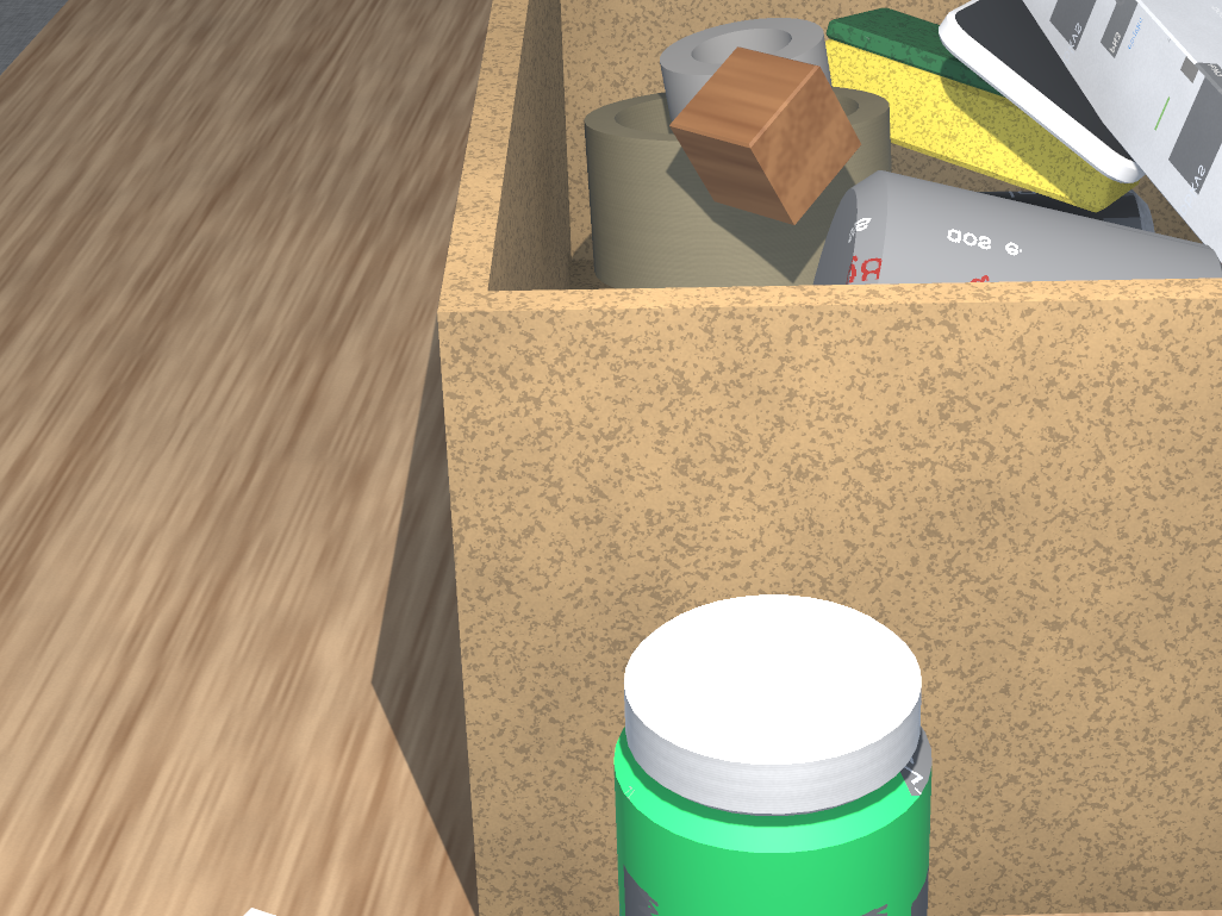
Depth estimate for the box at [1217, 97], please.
approx. 0.74 meters
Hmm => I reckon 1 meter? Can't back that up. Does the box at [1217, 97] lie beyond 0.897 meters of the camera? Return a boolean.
false
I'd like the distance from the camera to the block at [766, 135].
approx. 0.717 meters
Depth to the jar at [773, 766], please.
approx. 0.473 meters
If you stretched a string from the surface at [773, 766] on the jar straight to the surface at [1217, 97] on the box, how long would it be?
approx. 0.332 meters
